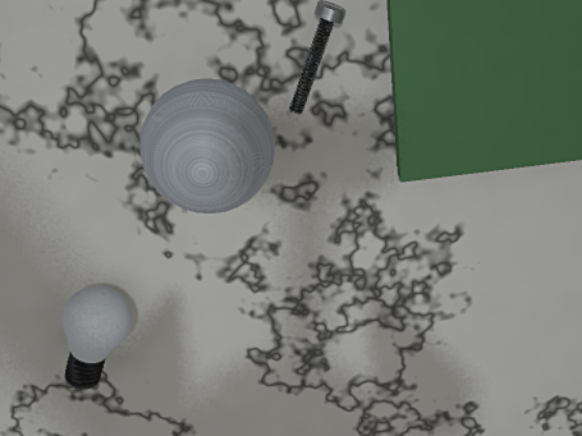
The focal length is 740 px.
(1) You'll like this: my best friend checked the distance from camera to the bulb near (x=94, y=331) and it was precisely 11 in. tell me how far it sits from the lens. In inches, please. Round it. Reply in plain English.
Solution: It's 11 in, as stated.
